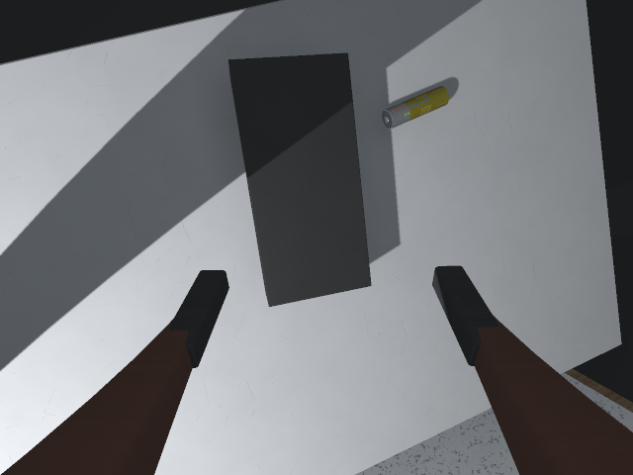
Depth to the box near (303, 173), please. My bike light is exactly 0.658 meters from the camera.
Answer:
0.3 meters
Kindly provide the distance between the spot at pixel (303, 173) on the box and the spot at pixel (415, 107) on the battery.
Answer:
0.146 meters
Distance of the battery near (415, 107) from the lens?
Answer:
0.344 meters
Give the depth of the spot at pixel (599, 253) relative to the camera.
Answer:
0.459 meters
